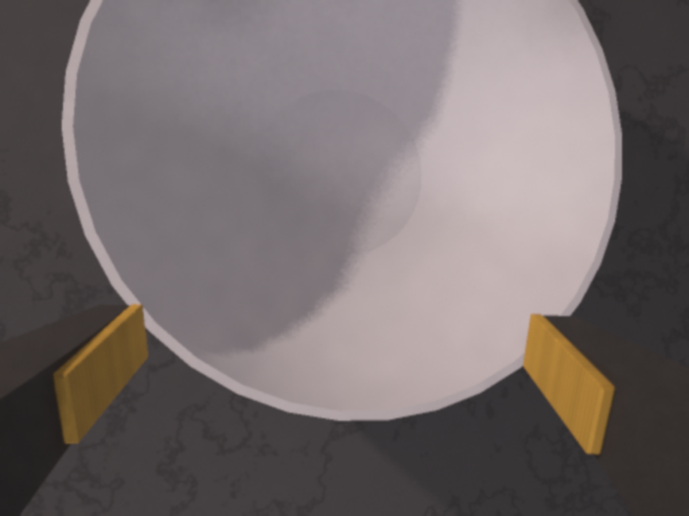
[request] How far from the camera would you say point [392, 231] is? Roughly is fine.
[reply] Estimated at 0.22 m.
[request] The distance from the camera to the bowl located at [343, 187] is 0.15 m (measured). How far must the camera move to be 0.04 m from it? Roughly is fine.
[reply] That would be 0.11 m.
